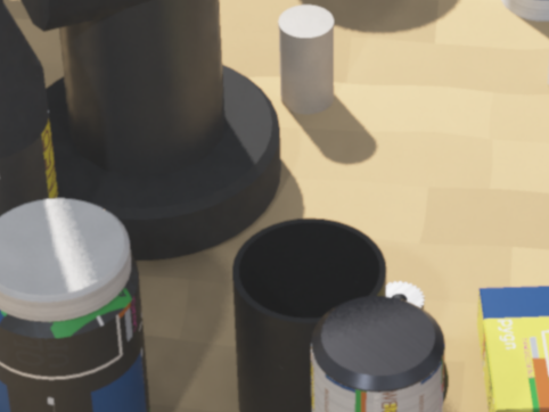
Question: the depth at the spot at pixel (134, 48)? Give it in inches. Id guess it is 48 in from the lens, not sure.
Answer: 40.8

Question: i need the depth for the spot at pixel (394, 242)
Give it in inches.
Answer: 43.2

